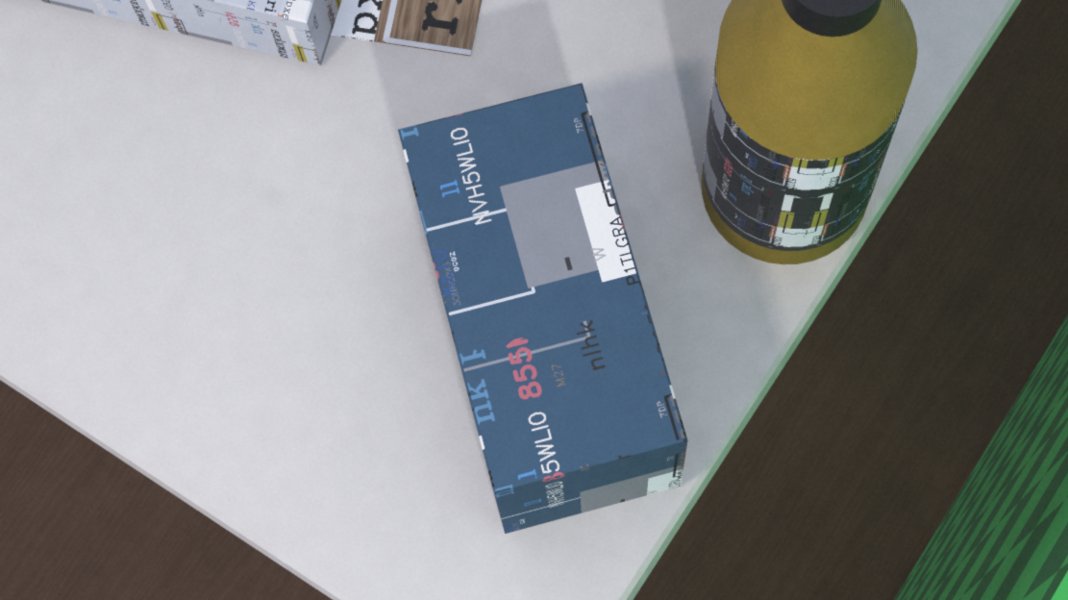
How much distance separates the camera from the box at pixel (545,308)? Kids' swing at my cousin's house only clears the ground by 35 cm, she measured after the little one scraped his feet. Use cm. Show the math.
Actual span: about 14.1 cm
Opposite edges: (495, 104), (601, 507)
Apparent span = sqrt((601 - 495)^2 + (507 - 104)^2) = 417 px
Focal length: about 1950 px
Depth = focal length * actual span / apparent span = 1950 * 14.1 / 417 = 65.9 cm
